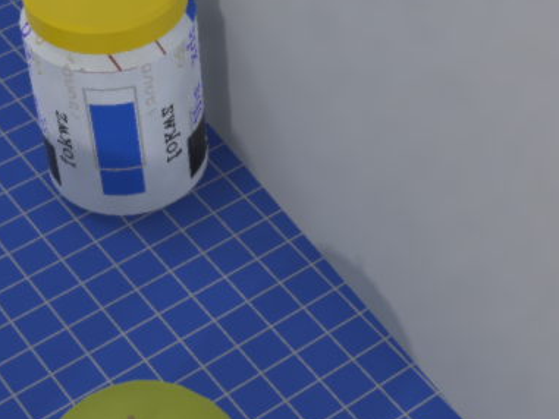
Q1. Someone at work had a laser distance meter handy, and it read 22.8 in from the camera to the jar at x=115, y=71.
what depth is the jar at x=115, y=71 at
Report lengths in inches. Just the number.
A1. 22.8

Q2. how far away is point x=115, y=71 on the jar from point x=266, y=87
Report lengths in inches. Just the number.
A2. 2.7

